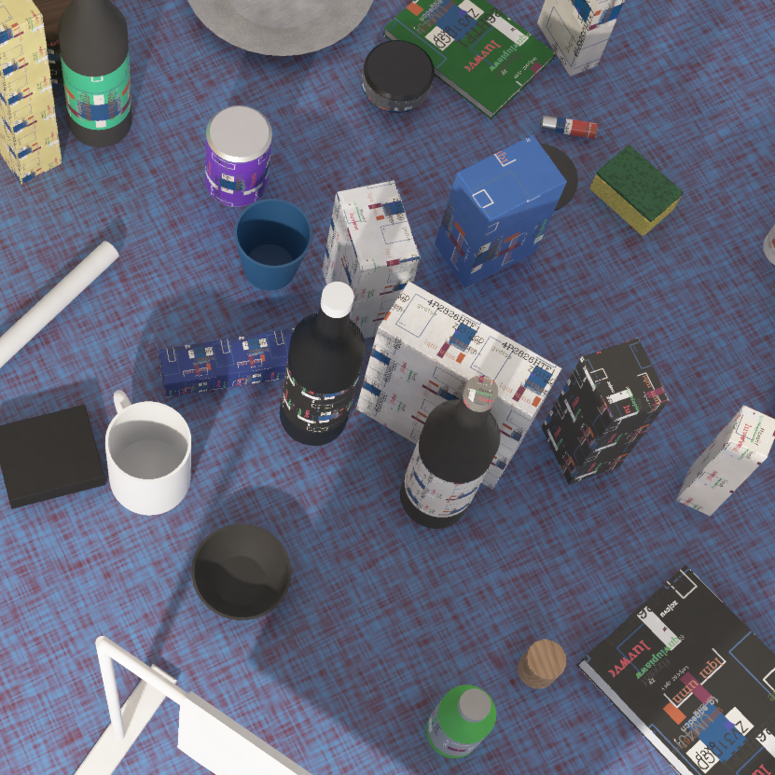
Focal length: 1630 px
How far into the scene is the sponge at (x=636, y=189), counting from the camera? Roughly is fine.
approximately 1.9 m
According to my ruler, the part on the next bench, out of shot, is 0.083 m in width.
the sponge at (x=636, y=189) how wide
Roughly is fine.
approximately 0.1 m
